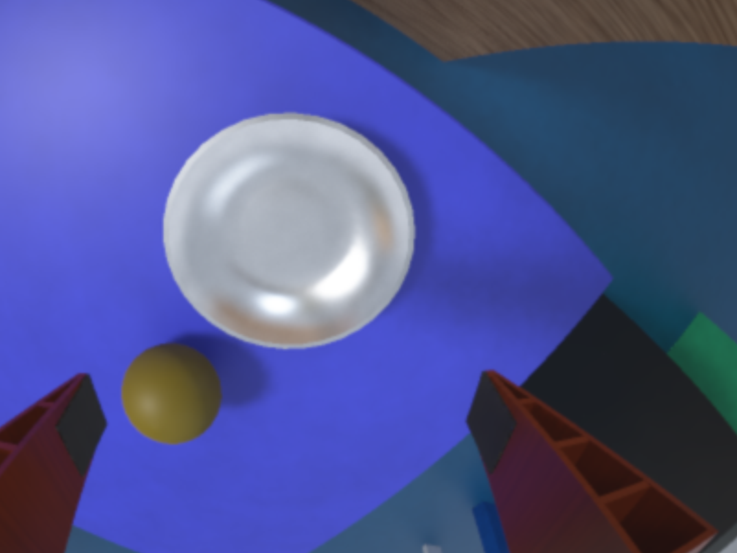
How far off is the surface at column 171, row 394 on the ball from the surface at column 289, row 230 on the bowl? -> about 11.5 cm
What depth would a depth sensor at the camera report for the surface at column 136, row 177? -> about 19.3 cm
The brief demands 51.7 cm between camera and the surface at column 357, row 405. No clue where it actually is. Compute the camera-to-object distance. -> about 29 cm
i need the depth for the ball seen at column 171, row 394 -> about 19.4 cm
